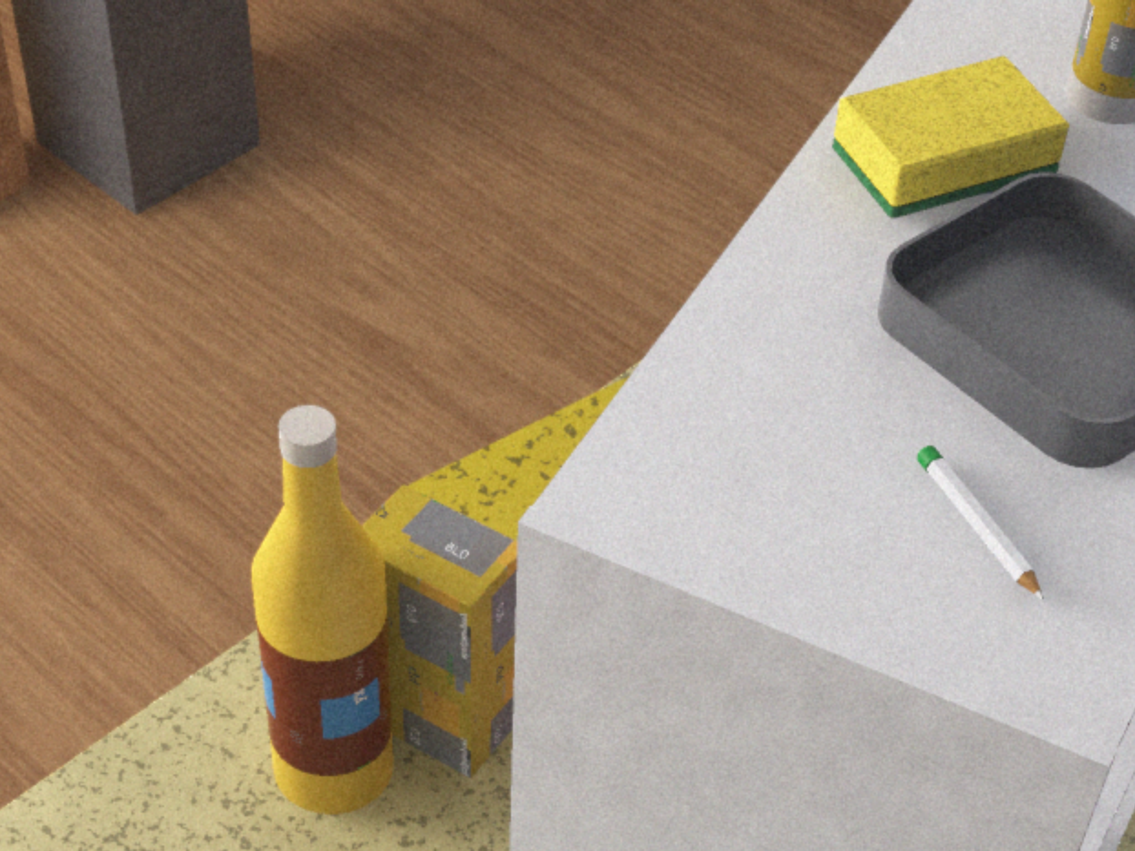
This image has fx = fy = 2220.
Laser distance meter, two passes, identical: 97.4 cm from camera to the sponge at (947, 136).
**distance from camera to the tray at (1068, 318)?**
about 93.6 cm

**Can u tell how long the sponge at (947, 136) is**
about 9.4 cm

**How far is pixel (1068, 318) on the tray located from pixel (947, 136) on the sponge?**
about 10.3 cm

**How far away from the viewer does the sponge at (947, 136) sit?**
97.4 cm

